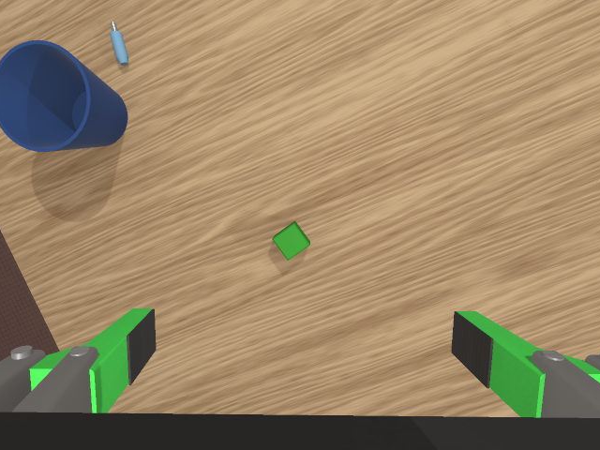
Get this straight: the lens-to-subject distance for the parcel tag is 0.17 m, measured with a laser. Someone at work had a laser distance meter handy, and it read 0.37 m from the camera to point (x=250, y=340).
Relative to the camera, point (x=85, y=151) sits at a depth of 0.35 m.
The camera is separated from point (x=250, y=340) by 0.37 m.
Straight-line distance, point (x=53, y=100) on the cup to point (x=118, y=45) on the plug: 0.08 m.
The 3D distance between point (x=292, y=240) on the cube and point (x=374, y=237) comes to 0.08 m.
